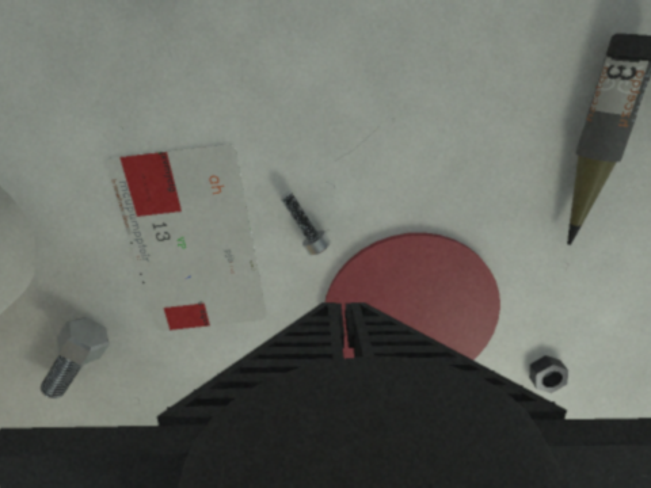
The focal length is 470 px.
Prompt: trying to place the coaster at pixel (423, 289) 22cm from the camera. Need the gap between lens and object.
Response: 22.1cm.

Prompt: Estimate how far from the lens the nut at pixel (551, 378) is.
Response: 24.8cm.

